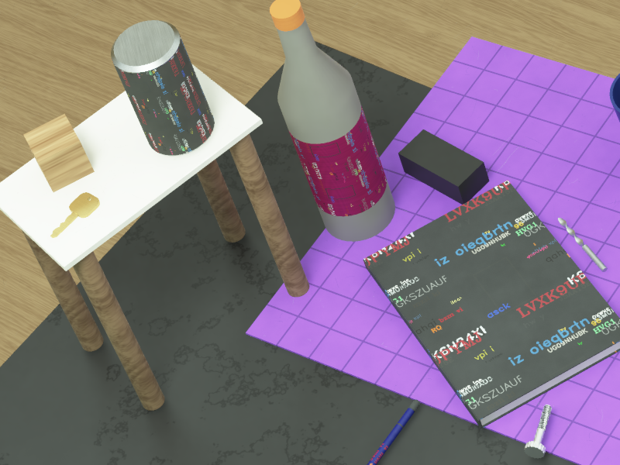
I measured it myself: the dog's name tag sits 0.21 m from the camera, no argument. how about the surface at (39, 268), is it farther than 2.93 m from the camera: yes
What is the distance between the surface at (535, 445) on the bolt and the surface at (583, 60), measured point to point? 1.39 m
